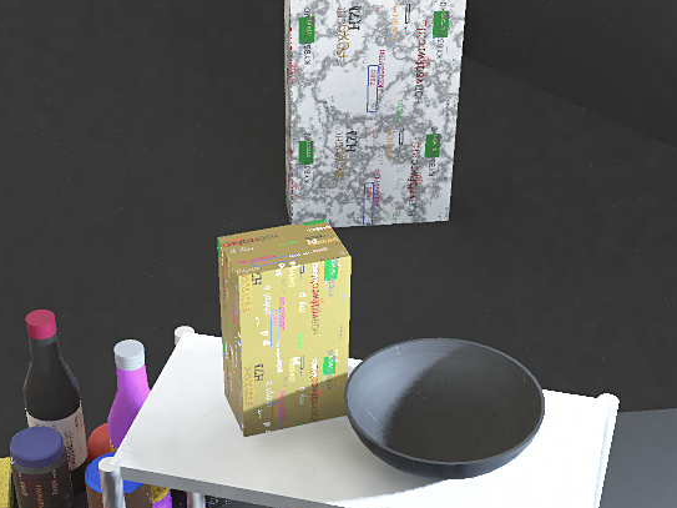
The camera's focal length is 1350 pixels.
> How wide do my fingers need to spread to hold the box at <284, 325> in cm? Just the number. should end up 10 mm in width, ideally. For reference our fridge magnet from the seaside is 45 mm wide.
10.5
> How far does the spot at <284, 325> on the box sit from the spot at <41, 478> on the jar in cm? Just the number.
45.2
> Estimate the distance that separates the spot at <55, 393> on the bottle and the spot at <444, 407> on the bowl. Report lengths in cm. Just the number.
47.1
